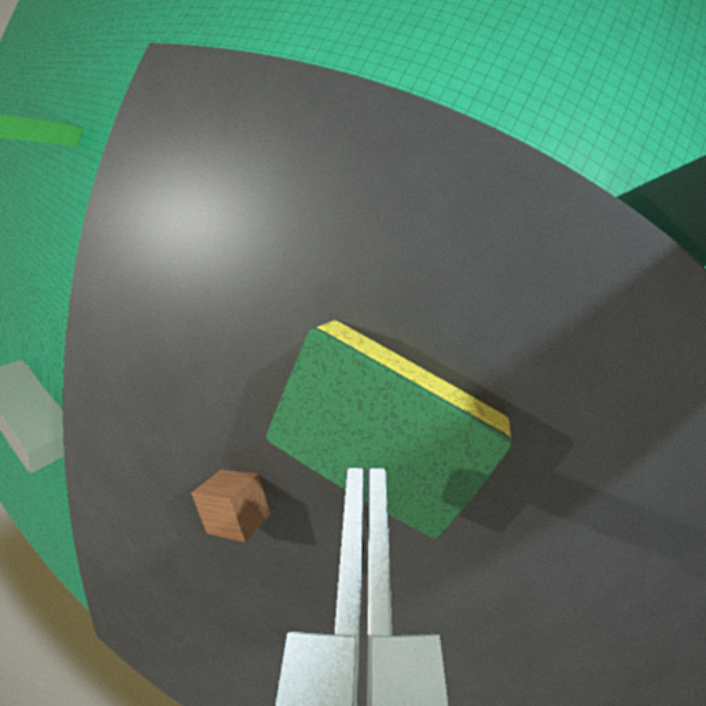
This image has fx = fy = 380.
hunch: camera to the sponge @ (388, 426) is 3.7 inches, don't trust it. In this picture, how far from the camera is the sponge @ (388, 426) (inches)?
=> 6.4
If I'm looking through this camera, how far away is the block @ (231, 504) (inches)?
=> 8
